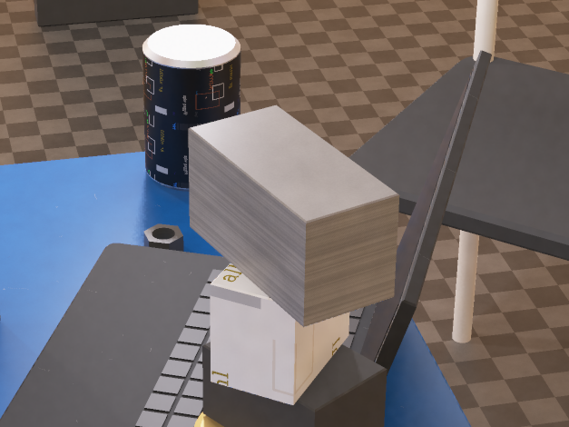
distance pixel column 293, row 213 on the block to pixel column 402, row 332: 159 millimeters
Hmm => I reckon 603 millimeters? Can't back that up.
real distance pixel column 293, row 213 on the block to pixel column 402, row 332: 159 millimeters
